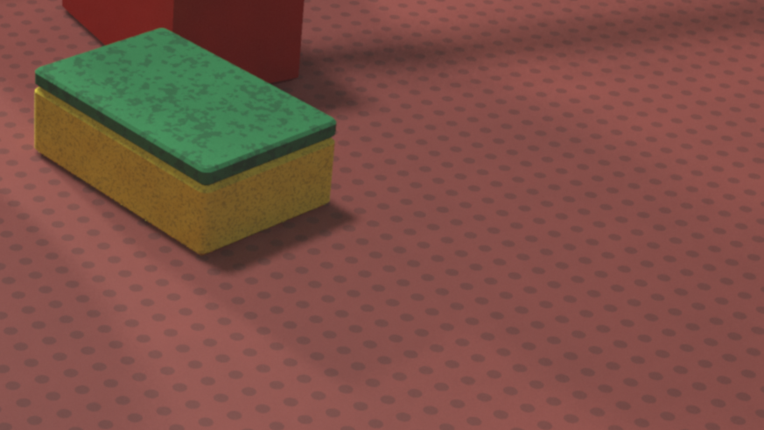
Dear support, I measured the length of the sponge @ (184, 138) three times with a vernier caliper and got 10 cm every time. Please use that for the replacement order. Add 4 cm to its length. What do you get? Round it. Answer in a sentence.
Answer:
That comes to 14 cm.
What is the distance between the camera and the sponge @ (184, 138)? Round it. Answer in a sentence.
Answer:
The distance from the camera to the sponge @ (184, 138) is 60 cm.
